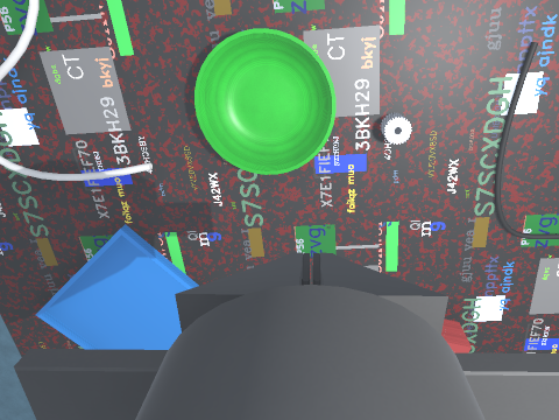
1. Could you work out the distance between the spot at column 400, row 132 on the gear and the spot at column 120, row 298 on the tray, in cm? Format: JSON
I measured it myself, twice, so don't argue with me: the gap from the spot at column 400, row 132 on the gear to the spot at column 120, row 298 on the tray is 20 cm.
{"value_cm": 20}
